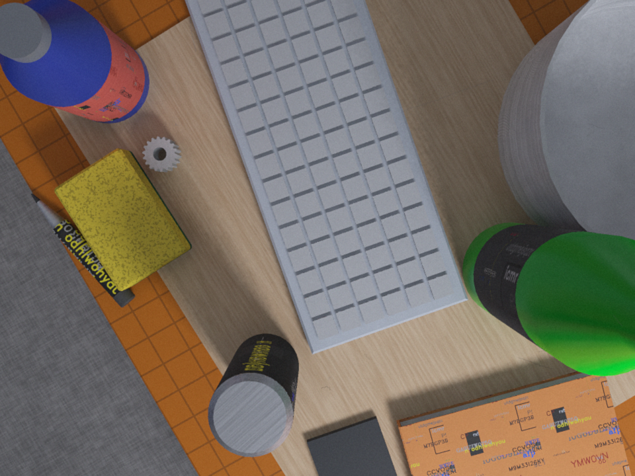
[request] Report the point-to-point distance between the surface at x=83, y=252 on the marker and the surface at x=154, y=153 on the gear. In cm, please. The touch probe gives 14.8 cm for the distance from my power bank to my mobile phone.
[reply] The distance is about 9.6cm.
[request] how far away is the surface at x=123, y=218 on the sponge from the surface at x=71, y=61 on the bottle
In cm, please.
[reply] ~14.1cm
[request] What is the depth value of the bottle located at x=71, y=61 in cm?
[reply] It's about 41.3cm away.
